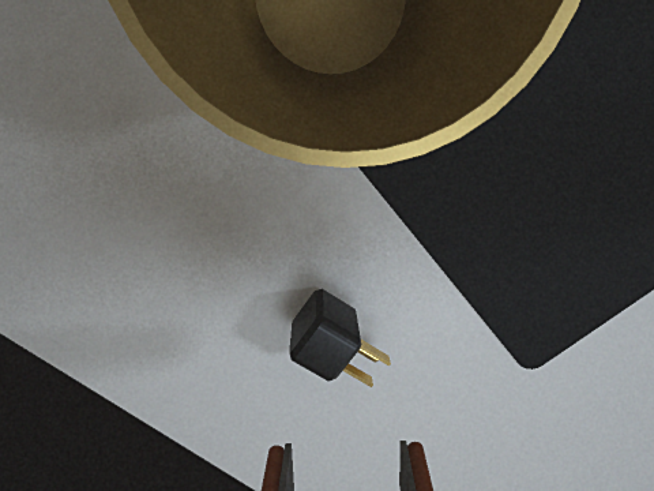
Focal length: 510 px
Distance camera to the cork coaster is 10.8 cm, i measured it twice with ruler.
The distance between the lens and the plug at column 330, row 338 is 20.2 cm.
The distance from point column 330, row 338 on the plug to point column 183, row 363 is 8.2 cm.
